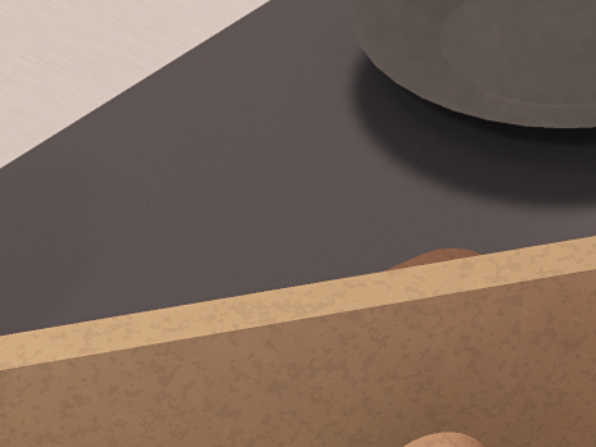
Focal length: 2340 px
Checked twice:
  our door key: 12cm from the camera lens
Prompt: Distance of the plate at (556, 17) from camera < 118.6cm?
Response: yep

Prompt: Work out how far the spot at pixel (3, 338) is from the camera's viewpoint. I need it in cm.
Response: 58.9cm

